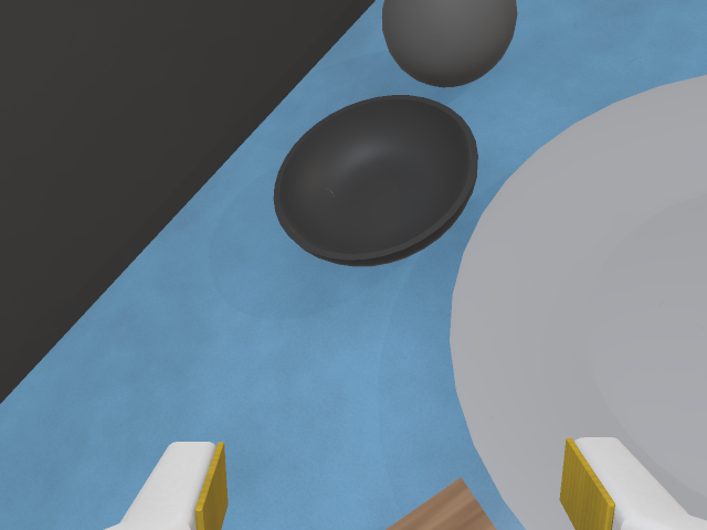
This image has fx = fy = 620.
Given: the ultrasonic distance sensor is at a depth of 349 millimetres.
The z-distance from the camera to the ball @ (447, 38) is 286 millimetres.
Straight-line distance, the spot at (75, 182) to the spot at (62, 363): 284 millimetres.
